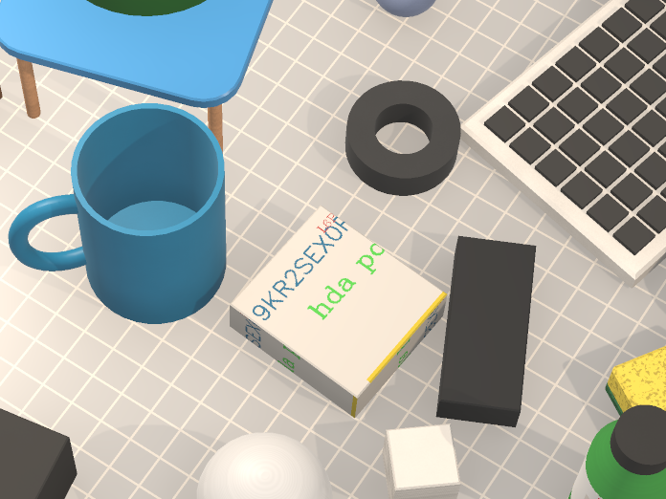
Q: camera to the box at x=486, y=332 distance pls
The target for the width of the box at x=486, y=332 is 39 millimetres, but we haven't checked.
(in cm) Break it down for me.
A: Actual span ≈ 4.2 cm
Opposite edges: (446, 327), (527, 336)
Apparent span = √((527 − 446)² + (336 − 327)²) = 81 px
Focal length ≈ 1930 px
Depth = focal length × actual span / apparent span = 1930 × 4.2 / 81 = 100.1 cm
